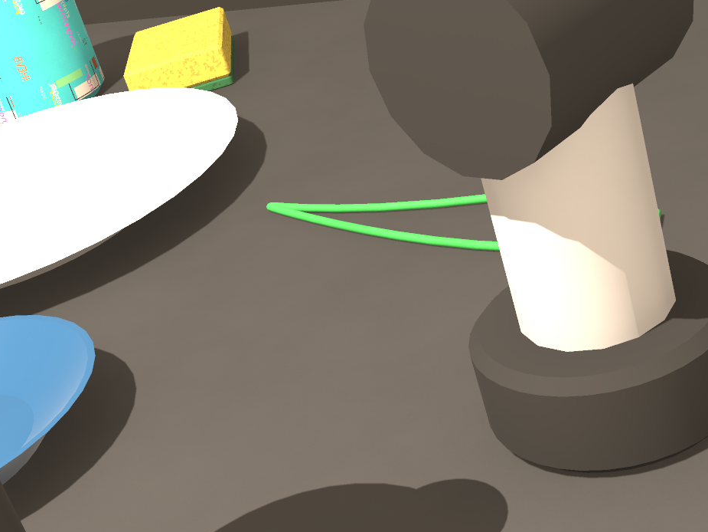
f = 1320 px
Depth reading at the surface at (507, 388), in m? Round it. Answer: about 0.39 metres
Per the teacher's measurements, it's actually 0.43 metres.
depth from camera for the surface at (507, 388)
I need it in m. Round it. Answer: 0.43 metres
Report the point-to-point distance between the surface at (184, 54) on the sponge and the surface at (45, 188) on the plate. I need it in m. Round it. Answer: about 0.15 metres
